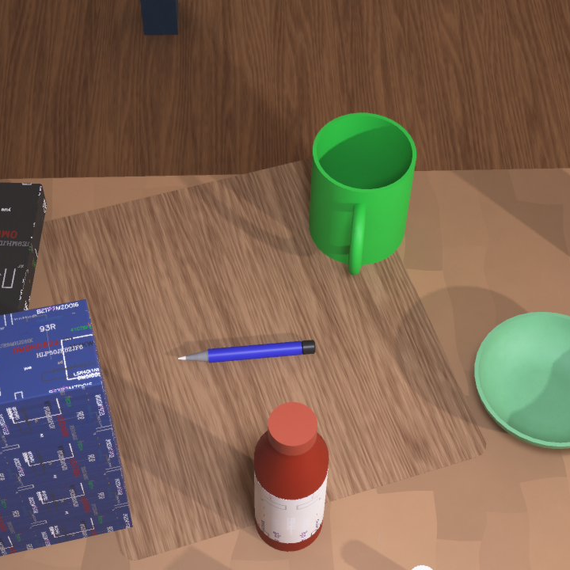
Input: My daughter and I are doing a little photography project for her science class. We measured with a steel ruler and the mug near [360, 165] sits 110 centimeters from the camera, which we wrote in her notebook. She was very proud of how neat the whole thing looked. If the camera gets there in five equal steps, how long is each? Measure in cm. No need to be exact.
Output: 22 centimeters
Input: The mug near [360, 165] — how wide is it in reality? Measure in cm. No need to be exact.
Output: 8 centimeters
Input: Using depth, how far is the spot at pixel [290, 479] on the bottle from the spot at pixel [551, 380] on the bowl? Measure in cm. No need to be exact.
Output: 29 centimeters
